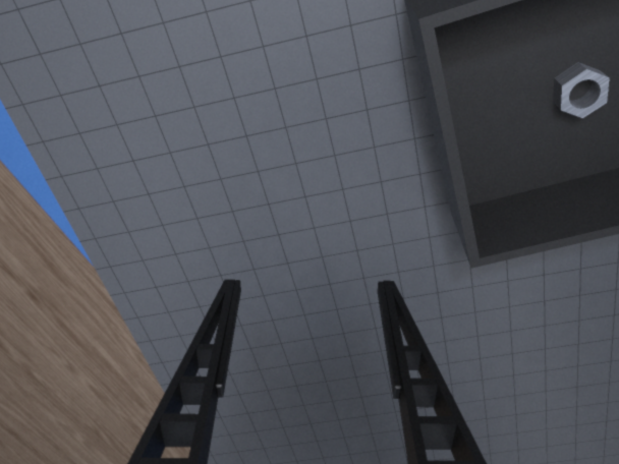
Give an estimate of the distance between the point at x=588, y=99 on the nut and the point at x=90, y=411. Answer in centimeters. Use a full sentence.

The 3D distance between the point at x=588, y=99 on the nut and the point at x=90, y=411 comes to 174.6 cm.

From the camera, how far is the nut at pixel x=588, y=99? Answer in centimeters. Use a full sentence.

The distance from the camera to the nut at pixel x=588, y=99 is 24.8 cm.

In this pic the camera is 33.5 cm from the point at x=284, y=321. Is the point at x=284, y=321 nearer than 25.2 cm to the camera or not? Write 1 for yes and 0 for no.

0

